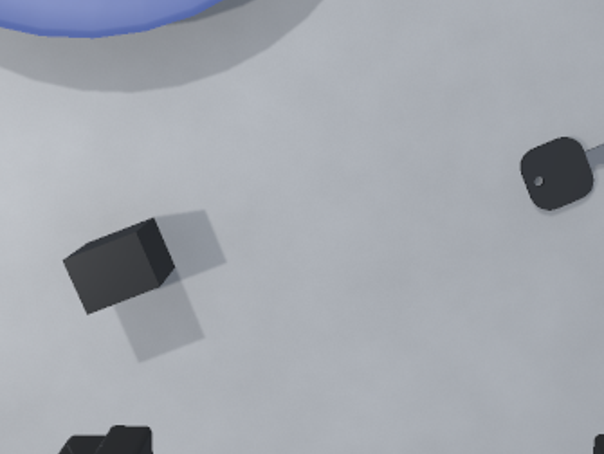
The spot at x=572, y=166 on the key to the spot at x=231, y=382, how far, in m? Approximately 0.163 m
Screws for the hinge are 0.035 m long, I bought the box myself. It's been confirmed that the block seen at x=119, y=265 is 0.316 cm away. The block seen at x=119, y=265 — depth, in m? About 0.316 m, going by the photo. Is 0.316 cm a typo?
